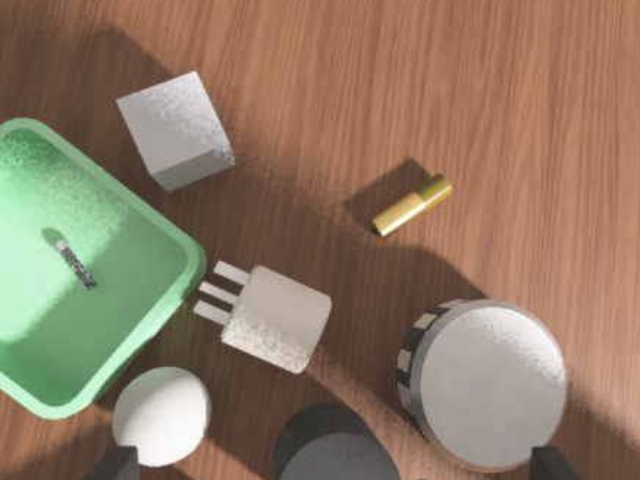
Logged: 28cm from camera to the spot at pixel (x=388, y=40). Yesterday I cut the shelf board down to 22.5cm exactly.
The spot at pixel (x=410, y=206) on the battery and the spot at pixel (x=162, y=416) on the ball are 15.6cm apart.
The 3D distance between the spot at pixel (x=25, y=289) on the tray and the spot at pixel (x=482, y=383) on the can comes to 22.8cm.
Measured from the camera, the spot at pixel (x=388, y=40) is 28cm away.
